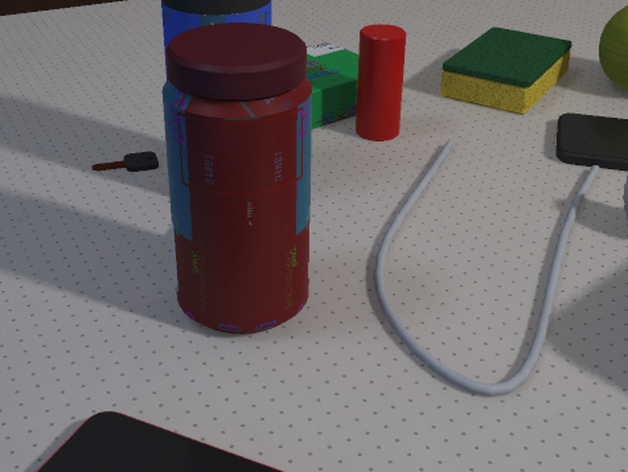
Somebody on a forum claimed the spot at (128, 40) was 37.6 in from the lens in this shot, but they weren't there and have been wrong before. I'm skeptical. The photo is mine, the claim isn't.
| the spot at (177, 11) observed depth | 18.1 in |
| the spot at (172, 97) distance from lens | 14.3 in |
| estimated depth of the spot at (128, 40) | 30.1 in |
